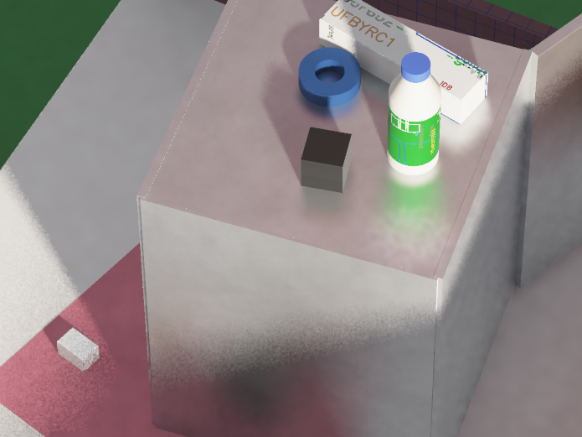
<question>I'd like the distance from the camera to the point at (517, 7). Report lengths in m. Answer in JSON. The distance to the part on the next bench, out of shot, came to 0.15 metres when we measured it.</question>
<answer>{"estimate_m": 5.51}</answer>
